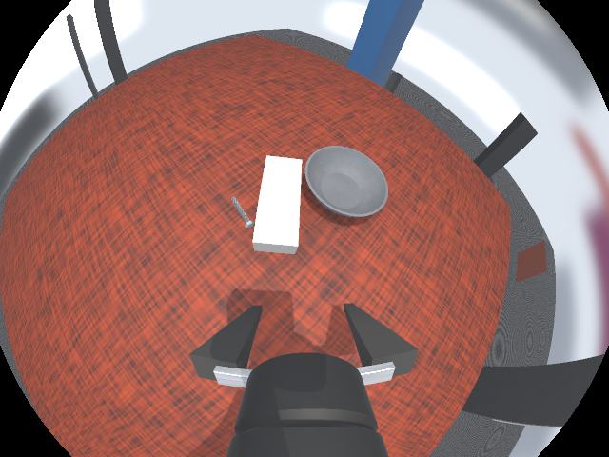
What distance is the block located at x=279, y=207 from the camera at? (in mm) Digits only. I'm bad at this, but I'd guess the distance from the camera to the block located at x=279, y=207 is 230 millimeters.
211
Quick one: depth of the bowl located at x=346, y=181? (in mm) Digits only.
273
